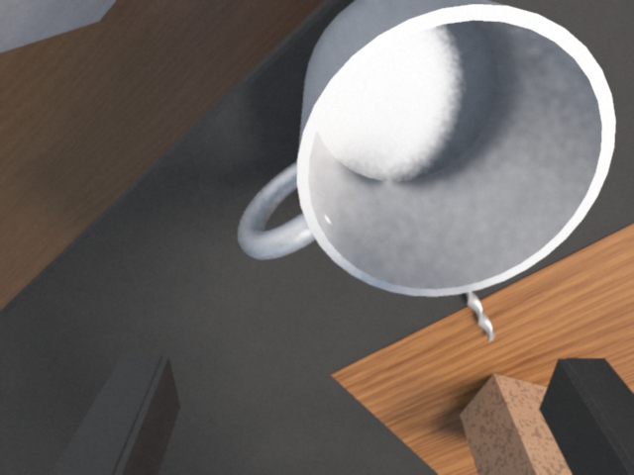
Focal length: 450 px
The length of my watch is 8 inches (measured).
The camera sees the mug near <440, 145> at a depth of 8 inches.
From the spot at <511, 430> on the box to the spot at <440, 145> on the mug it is 6.9 inches.
